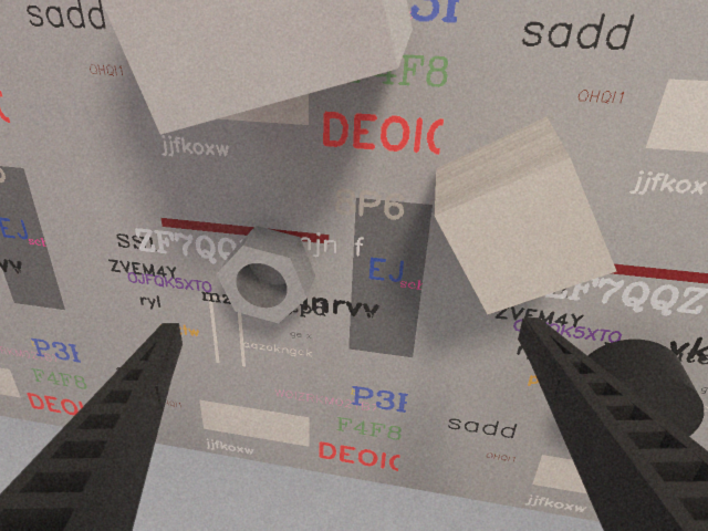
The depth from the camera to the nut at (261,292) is 0.22m.
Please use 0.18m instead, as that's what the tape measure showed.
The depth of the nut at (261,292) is 0.18m.
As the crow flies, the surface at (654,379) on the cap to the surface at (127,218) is 0.17m.
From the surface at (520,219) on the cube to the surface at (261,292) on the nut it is 0.09m.
